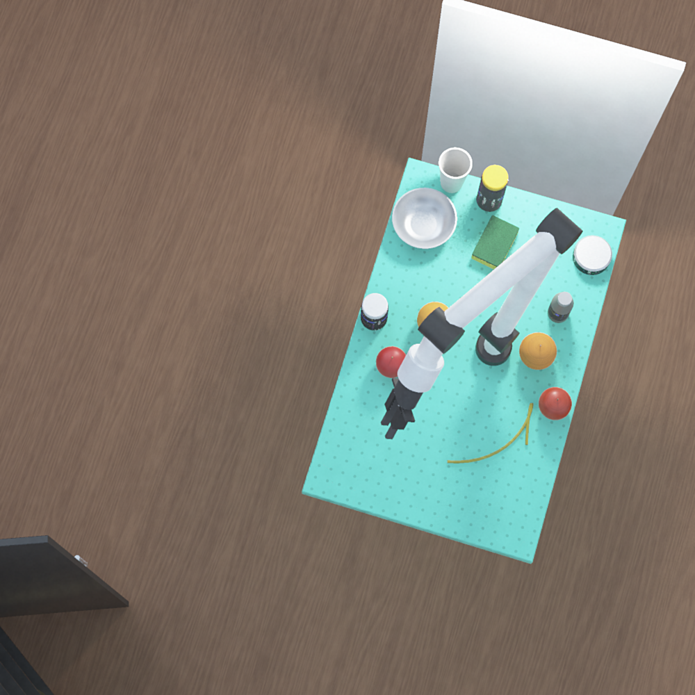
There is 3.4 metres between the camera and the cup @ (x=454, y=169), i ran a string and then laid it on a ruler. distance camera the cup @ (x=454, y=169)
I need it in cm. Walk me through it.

Distance from the camera = 340.0 cm (from the question)
There's nothing to calculate: the depth is 340.0 cm.
